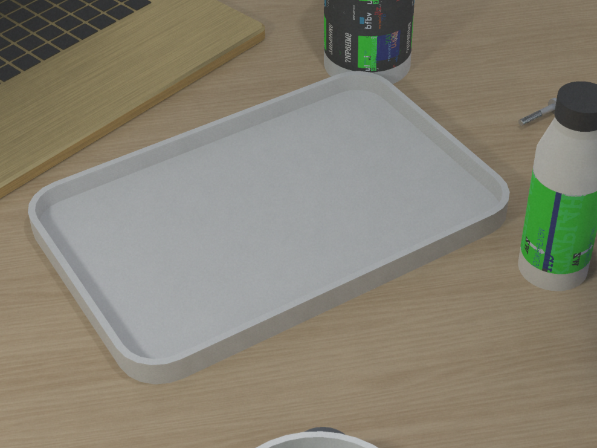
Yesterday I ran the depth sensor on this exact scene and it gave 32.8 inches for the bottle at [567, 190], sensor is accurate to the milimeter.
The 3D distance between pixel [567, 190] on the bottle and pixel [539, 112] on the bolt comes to 9.3 inches.
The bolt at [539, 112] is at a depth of 41.5 inches.
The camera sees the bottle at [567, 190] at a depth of 32.8 inches.
